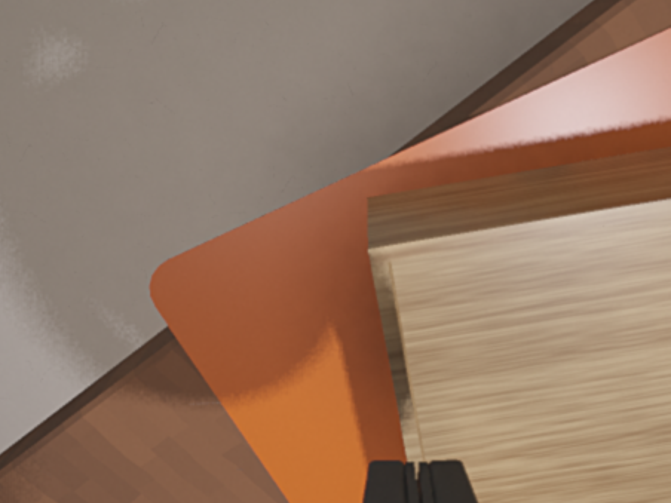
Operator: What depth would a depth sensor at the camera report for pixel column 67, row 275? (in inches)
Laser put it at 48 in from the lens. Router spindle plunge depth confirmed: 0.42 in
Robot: 48 in.
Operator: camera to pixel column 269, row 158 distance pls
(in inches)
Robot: Approx. 43.6 in.
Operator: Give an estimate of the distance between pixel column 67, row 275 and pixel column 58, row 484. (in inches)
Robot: Approx. 44.1 in.
